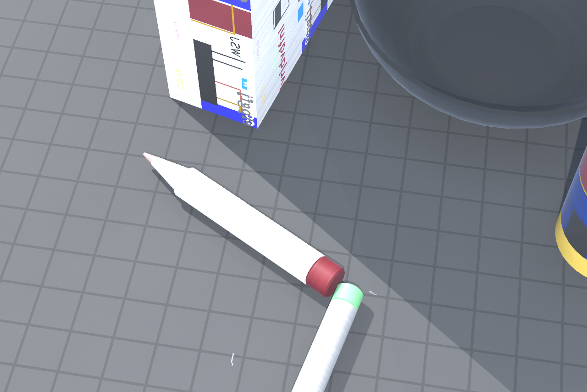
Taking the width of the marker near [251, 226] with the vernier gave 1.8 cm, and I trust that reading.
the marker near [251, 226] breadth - 1.8 cm
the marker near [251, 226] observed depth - 54.2 cm
